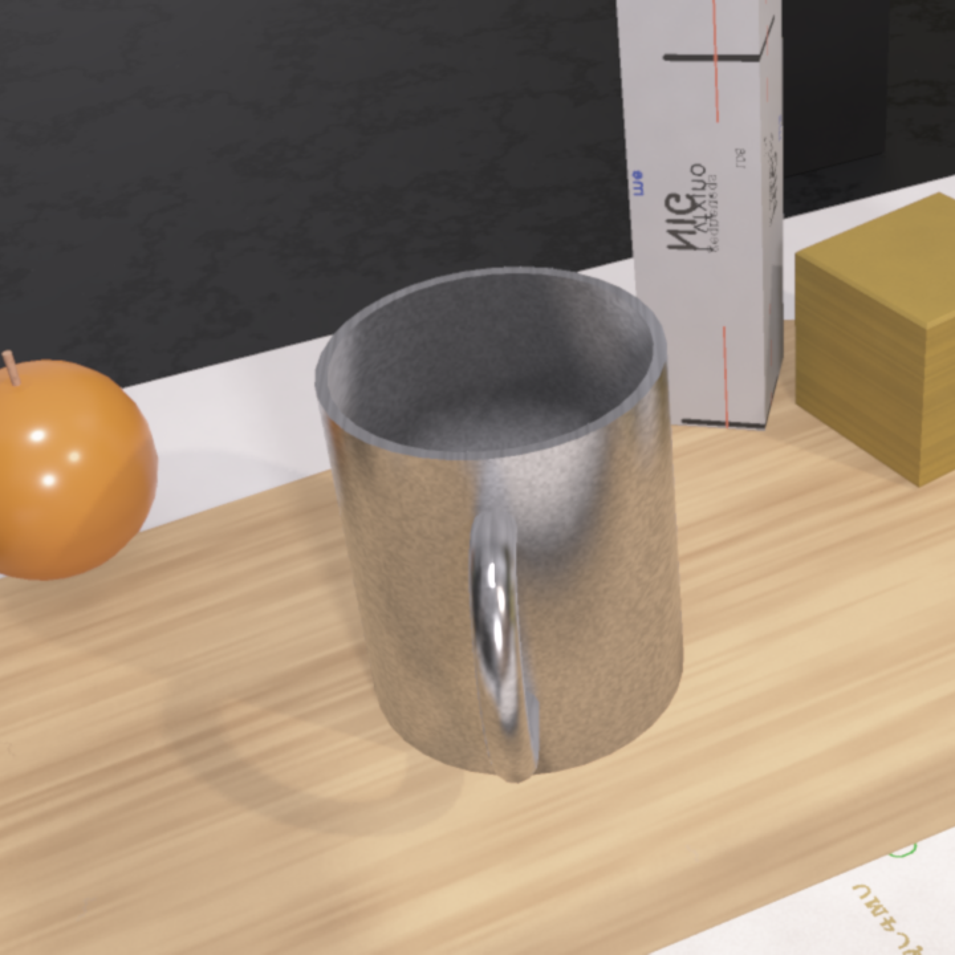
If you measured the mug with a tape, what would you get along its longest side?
Maybe 12.5 centimeters.

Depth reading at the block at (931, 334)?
Roughly 46.8 centimeters from the viewpoint.

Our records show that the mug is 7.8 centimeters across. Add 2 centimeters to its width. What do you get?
That would be 9.8 centimeters.

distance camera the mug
That's 37.7 centimeters.

